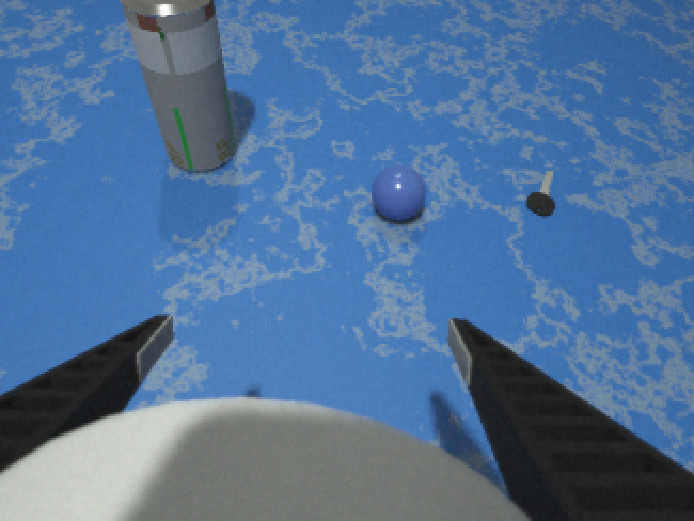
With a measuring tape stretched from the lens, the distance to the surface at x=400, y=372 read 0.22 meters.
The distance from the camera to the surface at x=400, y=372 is 0.22 meters.
